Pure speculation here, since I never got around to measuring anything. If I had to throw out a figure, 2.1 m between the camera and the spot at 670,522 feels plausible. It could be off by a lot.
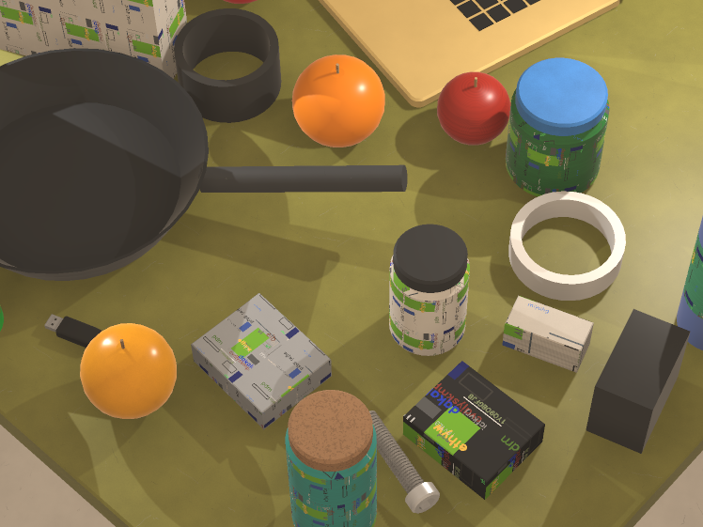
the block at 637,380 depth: 1.28 m.
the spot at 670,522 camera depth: 2.04 m.
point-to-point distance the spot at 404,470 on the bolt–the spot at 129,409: 0.21 m.
